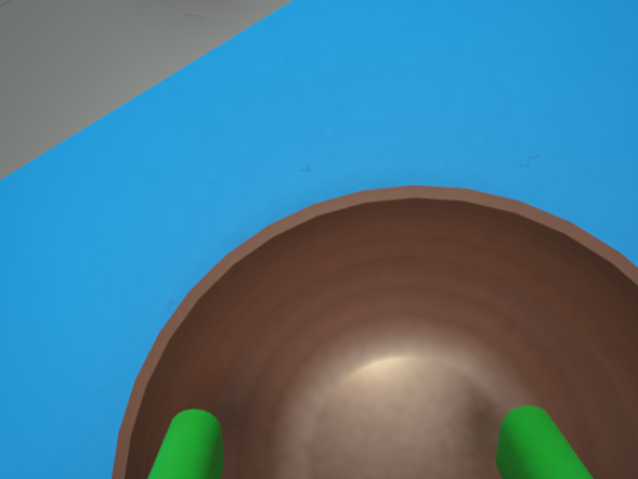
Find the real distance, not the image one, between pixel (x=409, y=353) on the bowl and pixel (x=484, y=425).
2.7 cm
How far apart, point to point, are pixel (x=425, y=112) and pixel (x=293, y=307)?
7.4 cm
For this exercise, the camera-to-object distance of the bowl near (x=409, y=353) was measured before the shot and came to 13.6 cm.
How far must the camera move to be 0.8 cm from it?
12.8 cm
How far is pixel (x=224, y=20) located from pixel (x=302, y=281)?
9.6 cm
